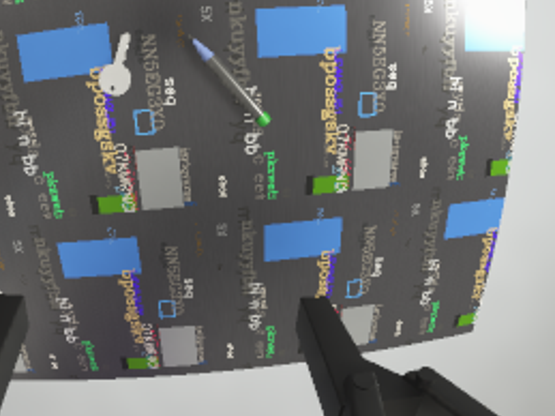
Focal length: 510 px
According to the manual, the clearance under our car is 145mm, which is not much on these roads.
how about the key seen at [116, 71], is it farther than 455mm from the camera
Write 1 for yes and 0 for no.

0

